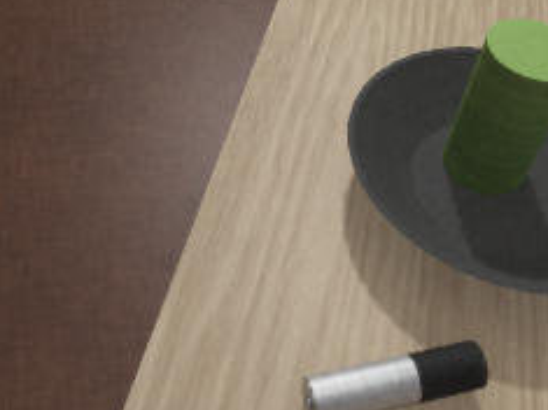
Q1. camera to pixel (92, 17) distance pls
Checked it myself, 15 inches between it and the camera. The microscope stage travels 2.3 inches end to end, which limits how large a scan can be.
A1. 15 inches

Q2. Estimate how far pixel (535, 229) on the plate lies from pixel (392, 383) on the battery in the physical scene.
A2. 5 inches

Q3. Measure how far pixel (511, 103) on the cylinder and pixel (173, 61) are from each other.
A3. 7 inches

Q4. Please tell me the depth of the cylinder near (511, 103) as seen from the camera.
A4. 11 inches

